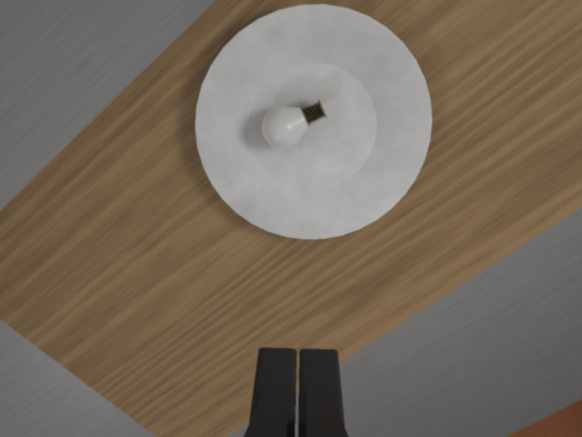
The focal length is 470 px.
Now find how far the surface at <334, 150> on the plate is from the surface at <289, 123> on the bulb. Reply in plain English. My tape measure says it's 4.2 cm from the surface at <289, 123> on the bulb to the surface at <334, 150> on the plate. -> As the crow flies, the surface at <289, 123> on the bulb to the surface at <334, 150> on the plate is 4.2 cm.
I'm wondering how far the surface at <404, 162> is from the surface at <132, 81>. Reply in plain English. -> Measured point to point, the surface at <132, 81> and the surface at <404, 162> are 17.1 cm apart.
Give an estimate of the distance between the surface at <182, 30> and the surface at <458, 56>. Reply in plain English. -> Measured in 3D, the distance from the surface at <182, 30> to the surface at <458, 56> is 16.1 cm.
